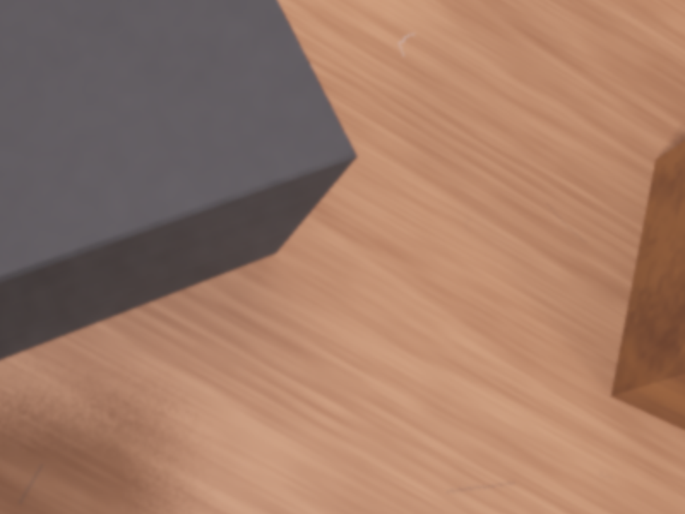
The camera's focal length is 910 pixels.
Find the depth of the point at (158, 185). Approximately 11 centimetres
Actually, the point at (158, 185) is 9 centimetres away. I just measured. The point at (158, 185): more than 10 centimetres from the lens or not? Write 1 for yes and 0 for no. 0
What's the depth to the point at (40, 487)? Approximately 11 centimetres
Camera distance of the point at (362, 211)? Approximately 14 centimetres
